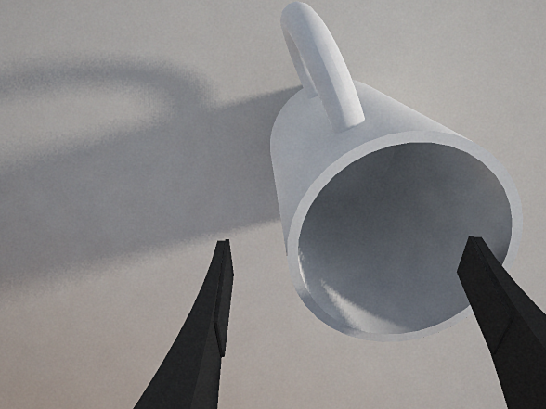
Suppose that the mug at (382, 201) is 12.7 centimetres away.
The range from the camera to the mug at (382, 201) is 12.7 centimetres.
